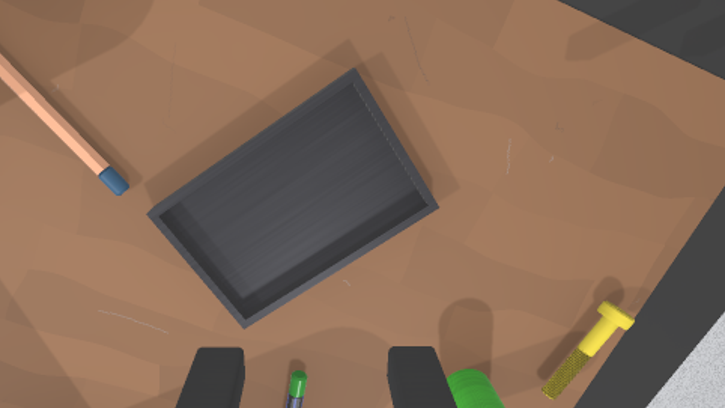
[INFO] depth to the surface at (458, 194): 8.5 inches
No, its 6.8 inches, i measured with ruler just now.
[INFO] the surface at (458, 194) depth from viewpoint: 6.8 inches
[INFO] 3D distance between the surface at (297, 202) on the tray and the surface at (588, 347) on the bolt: 4.9 inches
